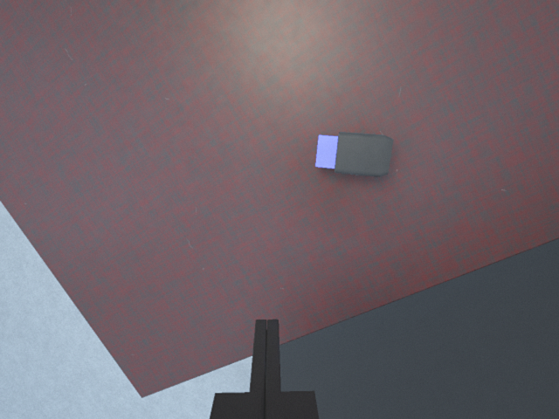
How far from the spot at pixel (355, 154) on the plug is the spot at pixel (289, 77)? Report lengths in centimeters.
8 cm
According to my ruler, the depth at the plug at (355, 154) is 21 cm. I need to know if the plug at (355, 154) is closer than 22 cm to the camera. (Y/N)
Y
